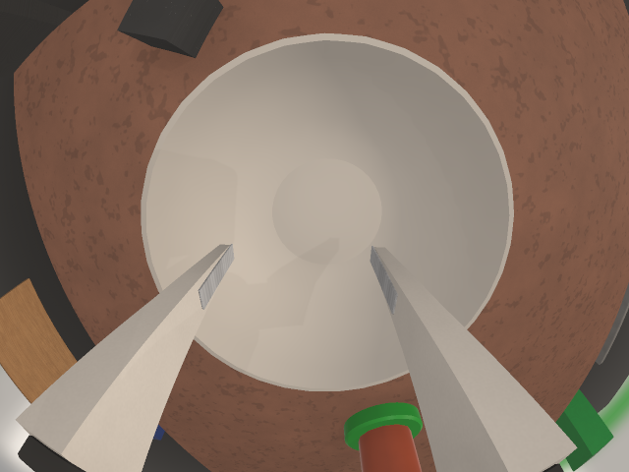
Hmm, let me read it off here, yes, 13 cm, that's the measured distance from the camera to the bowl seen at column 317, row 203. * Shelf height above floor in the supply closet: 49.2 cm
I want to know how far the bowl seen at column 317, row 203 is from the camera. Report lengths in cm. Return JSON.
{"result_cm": 13}
